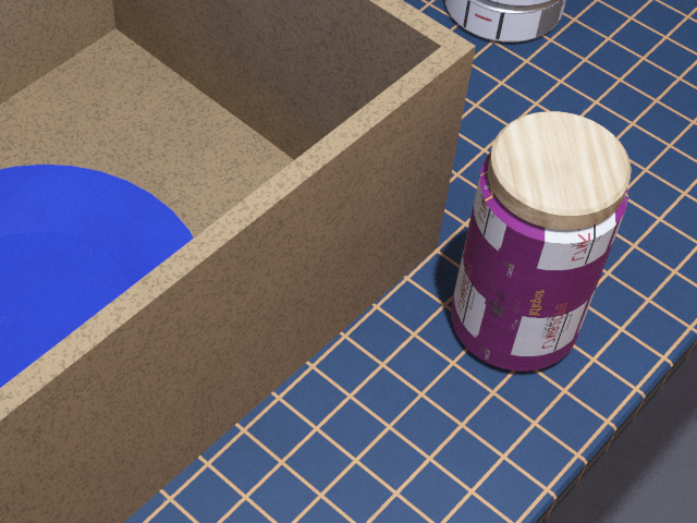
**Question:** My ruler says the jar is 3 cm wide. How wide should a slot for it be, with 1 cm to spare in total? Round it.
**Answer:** 4 cm

